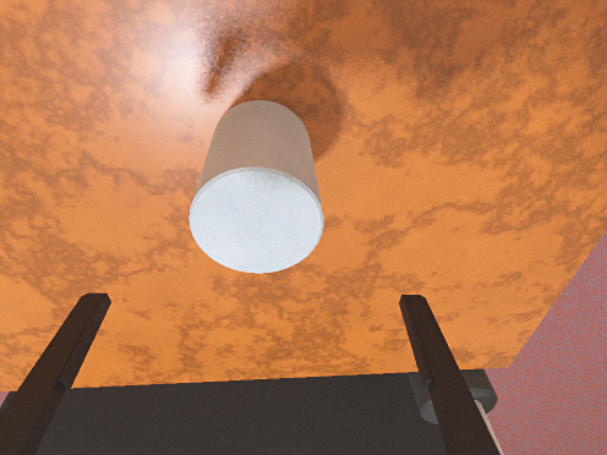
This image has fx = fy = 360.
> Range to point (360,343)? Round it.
about 0.35 m
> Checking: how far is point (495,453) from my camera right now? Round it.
about 0.08 m
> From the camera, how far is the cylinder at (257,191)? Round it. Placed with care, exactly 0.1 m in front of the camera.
0.1 m
